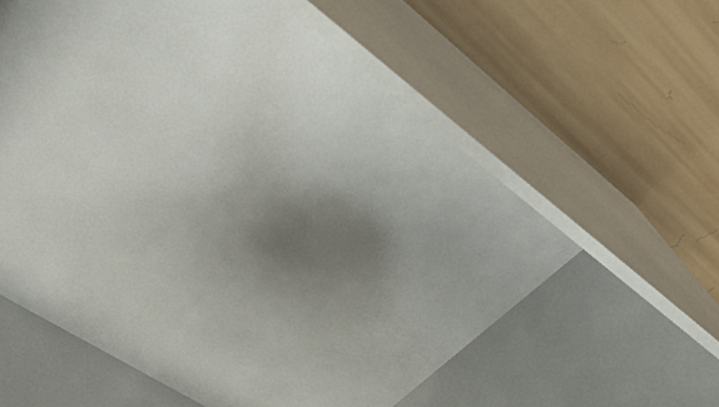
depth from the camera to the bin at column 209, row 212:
21.1 centimetres
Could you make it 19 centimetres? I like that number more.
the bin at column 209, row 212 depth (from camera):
21.1 centimetres
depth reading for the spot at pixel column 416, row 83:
10.8 centimetres
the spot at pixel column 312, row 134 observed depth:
19.9 centimetres
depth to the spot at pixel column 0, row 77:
18.5 centimetres
